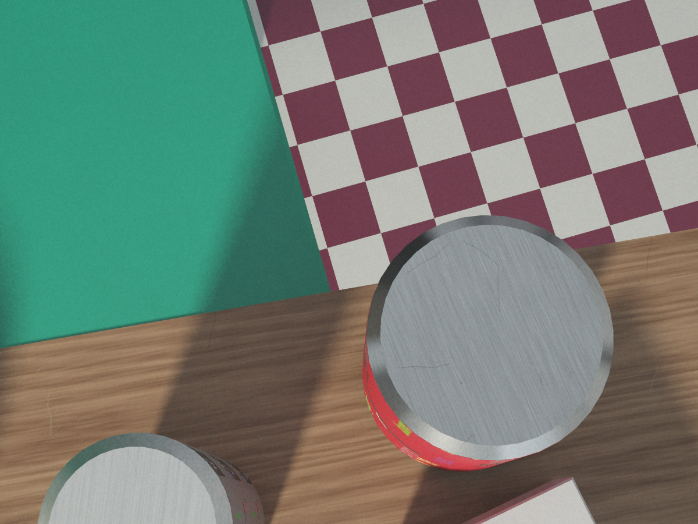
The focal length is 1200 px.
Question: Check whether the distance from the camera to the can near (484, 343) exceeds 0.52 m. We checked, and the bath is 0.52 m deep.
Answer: No

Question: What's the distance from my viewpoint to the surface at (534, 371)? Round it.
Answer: Approximately 0.35 m

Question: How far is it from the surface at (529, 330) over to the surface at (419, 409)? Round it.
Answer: Approximately 0.04 m

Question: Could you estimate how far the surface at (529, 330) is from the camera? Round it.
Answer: Approximately 0.35 m

